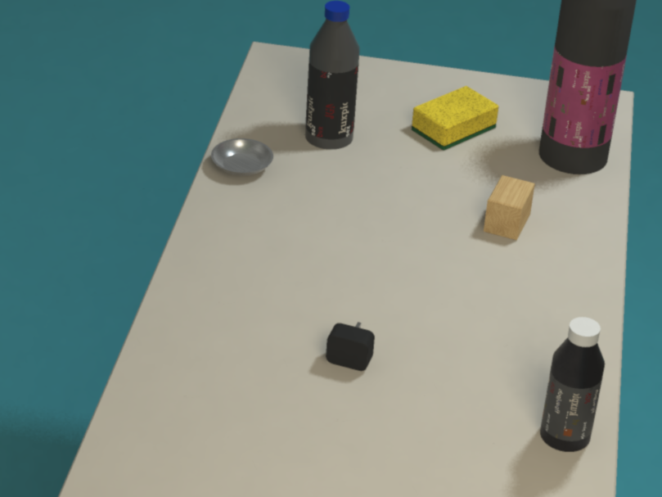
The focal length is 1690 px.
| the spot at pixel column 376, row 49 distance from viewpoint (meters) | 4 |
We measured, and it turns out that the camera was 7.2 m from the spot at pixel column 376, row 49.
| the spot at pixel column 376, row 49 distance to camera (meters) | 7.2 |
